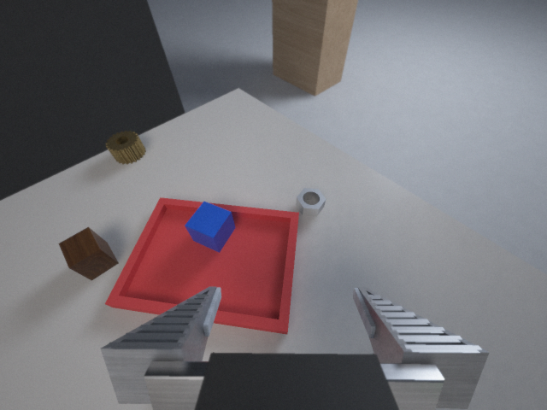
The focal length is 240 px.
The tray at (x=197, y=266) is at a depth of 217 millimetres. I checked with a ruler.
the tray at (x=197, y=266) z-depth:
217 millimetres
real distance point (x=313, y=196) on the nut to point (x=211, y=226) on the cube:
110 millimetres
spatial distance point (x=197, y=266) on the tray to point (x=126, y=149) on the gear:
171 millimetres
